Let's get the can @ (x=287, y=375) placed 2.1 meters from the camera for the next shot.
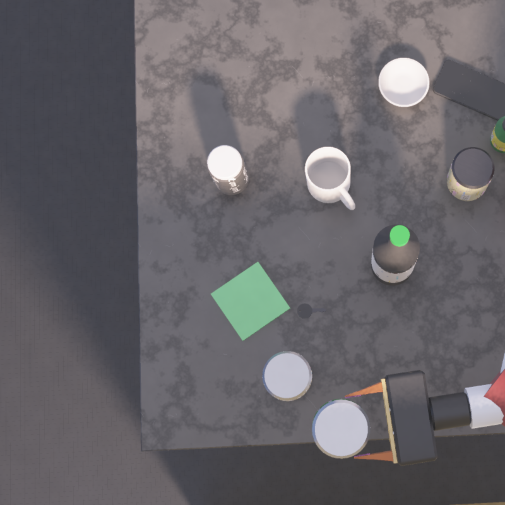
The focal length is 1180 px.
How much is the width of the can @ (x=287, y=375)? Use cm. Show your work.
Depth ~ 203.2 cm
Edge pixels: (262, 375), (311, 375)
Size in pixels = 311 - 262 = 49 px
Real size = depth * size in pixels / focal length = 203.2 * 49 / 1180 = 8.4 cm
